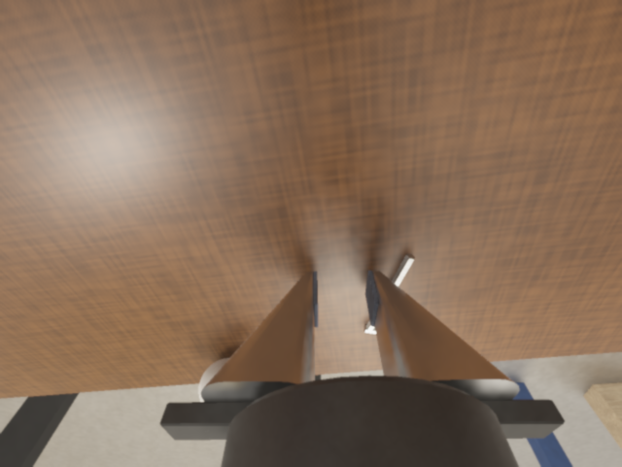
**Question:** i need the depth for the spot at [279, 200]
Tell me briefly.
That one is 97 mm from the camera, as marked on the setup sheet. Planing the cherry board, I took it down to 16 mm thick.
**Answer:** 97 mm, going by the figure you gave.

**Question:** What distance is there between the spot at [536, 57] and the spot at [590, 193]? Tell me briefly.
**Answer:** 52 mm

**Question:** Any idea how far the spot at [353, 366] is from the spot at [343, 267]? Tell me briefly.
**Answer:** It comes to 76 mm.

